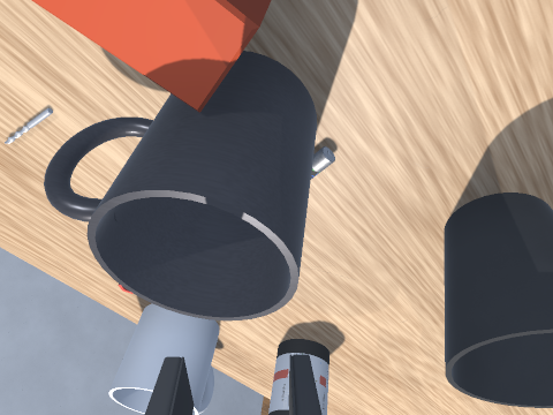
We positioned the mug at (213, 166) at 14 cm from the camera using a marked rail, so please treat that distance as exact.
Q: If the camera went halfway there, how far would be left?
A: 7 cm
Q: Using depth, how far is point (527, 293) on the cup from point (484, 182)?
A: 8.2 cm
